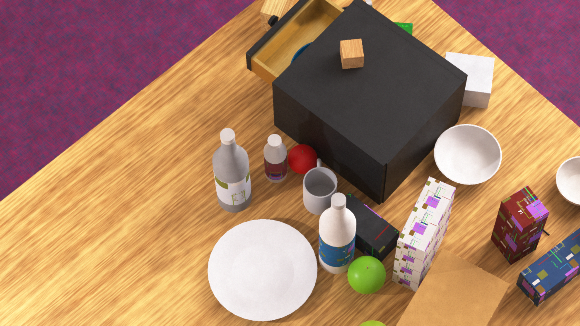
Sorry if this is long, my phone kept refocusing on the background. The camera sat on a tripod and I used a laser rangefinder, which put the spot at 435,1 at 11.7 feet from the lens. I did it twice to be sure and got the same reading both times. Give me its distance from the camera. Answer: 11.7 feet
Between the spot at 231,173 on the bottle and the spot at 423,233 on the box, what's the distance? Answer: Approximately 1.1 feet
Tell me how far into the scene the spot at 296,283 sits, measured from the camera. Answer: Approximately 8 feet
